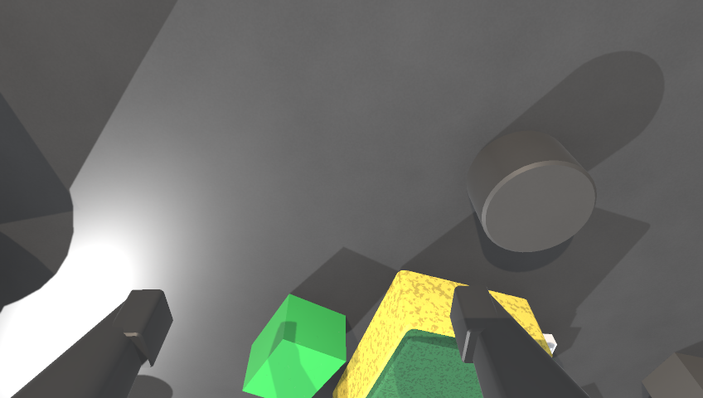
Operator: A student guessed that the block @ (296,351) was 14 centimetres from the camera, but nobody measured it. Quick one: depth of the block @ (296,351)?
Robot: 19.2 centimetres
